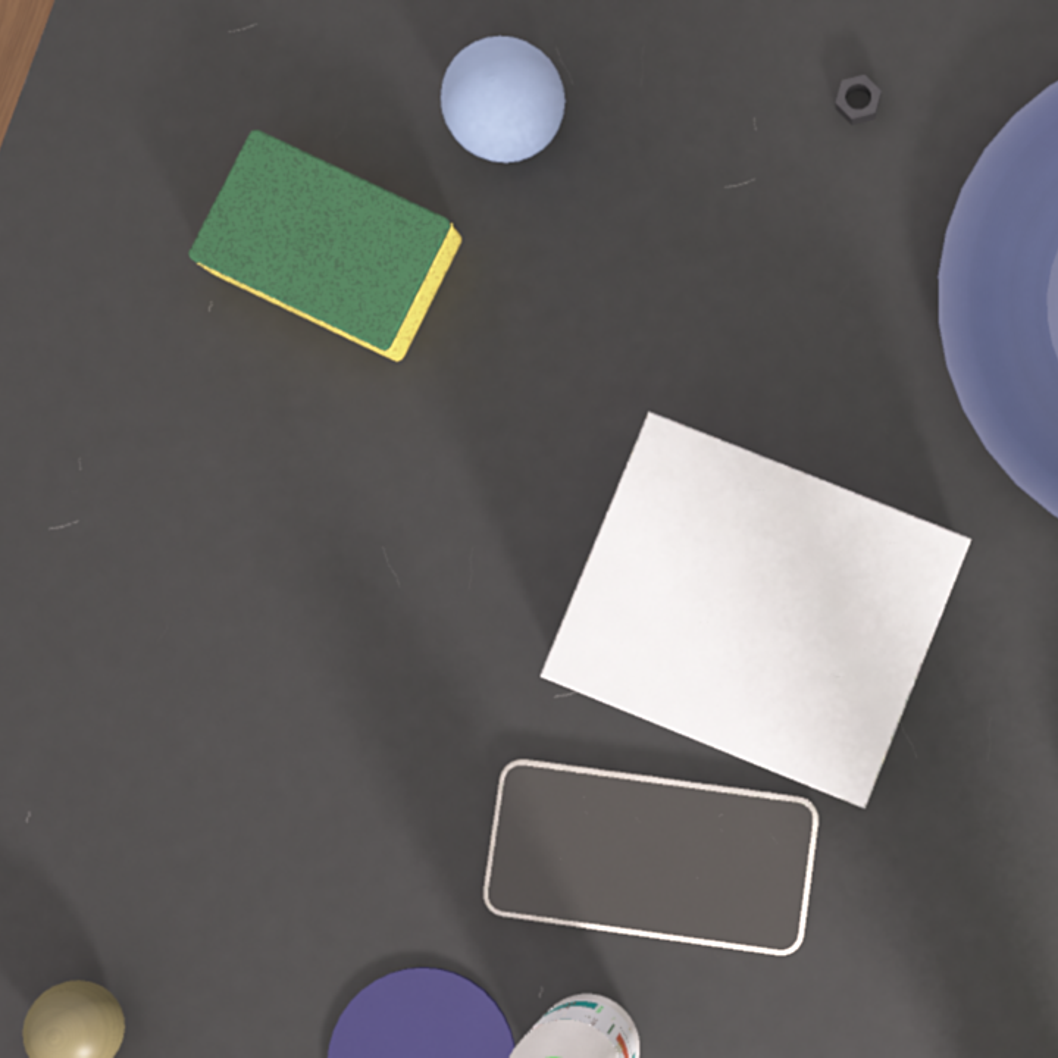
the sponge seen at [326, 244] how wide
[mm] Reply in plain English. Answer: Looks like 69mm.
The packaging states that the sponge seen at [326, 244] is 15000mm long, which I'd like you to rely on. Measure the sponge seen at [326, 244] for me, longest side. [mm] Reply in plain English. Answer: About 109mm, going by the photo. Is 15000mm a typo?
